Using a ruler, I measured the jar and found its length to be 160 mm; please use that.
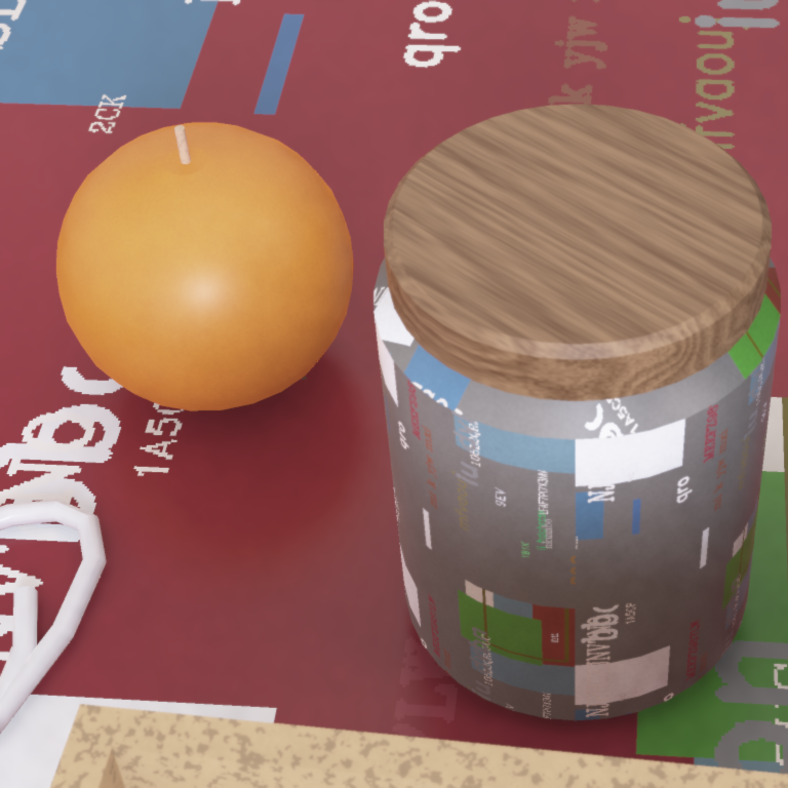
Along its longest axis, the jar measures 160 mm.
